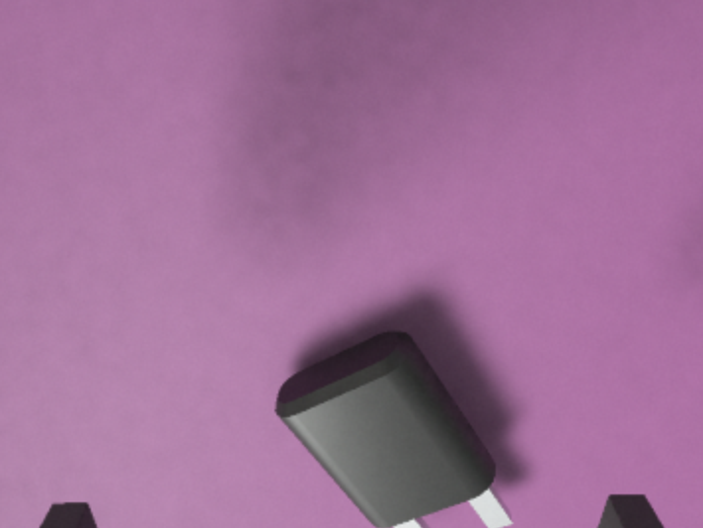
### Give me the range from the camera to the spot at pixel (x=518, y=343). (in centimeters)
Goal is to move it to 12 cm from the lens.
That's 13.9 cm.

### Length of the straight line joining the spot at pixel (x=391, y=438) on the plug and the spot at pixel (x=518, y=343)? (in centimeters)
Estimated: 3.7 cm.

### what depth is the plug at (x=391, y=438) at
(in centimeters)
Close to 13.4 cm.

